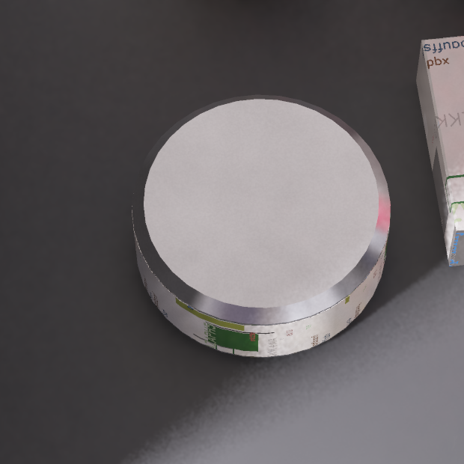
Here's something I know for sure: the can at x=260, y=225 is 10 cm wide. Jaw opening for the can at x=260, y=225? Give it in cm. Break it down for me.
True span ~ 10.0 cm (given)
Answer: 10.0 cm
